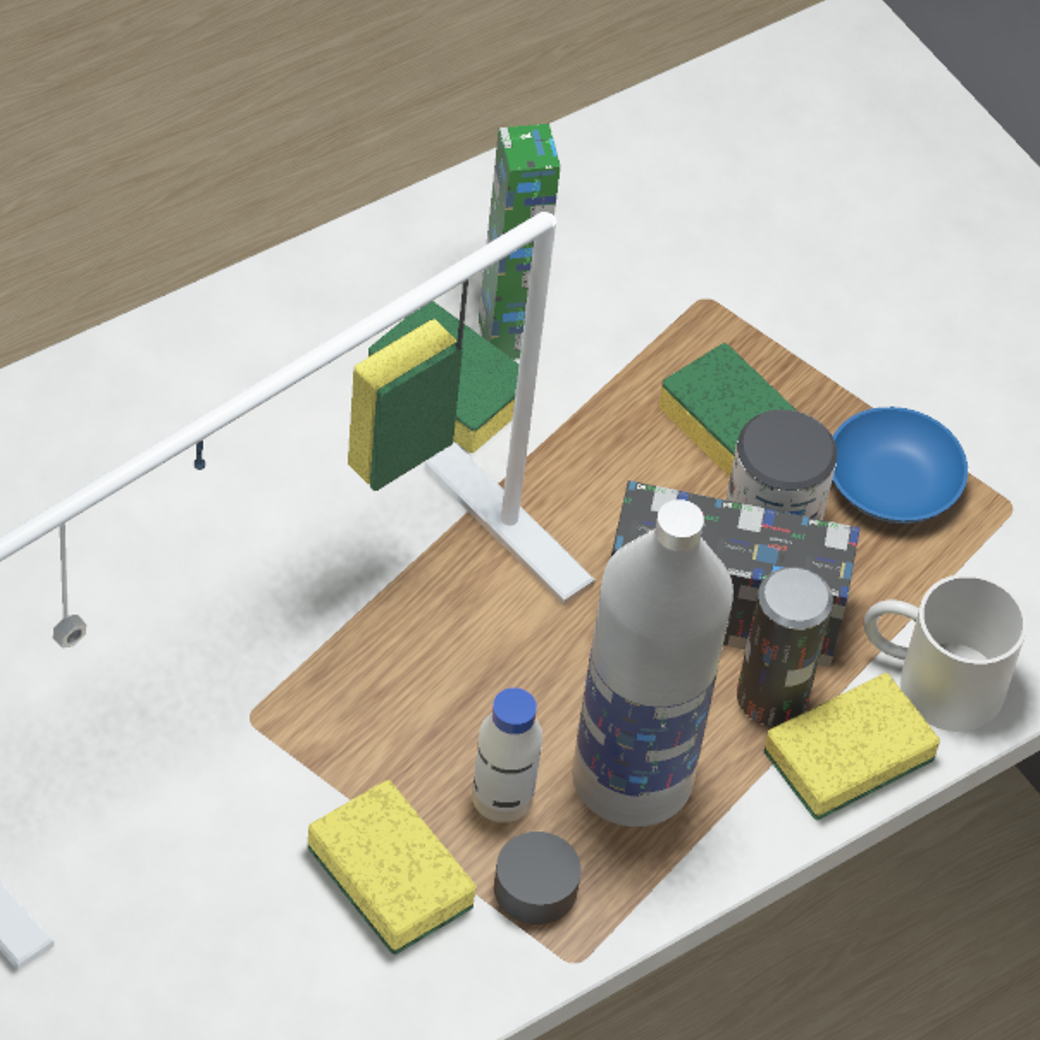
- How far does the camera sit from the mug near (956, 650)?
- 2.78 meters
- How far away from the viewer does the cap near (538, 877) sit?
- 2.6 meters
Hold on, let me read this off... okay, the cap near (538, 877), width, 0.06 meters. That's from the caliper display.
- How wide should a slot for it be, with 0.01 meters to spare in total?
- 0.07 meters
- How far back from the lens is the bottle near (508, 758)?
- 2.65 meters
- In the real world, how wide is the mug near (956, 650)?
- 0.11 meters
